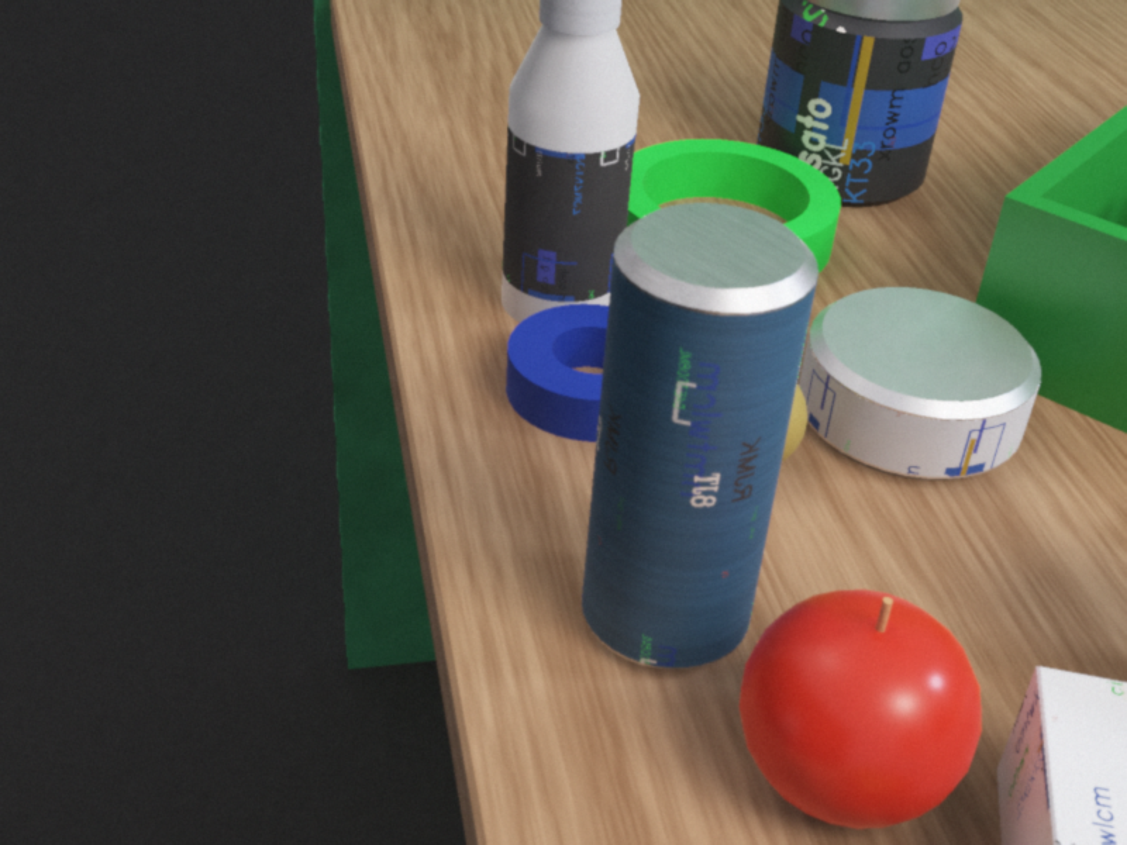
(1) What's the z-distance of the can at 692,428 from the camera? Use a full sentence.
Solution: The can at 692,428 sits 35.6 centimetres from the camera.
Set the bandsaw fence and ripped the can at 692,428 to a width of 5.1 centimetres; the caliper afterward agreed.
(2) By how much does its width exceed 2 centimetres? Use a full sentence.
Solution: Going by the figure you gave, it's 3.1 centimetres.
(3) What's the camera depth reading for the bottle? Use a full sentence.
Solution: The camera depth at the bottle is 51.8 centimetres.
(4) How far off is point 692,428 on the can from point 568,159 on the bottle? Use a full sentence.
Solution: Measured point to point, point 568,159 on the bottle and point 692,428 on the can are 19.2 centimetres apart.
